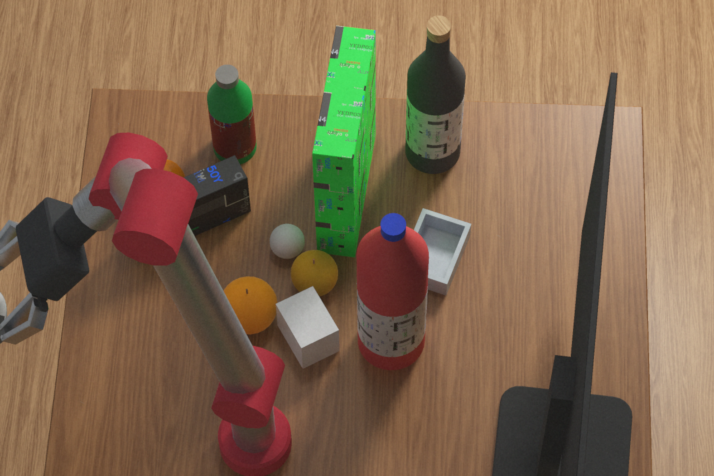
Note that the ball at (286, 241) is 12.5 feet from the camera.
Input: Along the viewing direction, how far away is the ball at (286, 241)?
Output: 12.5 feet
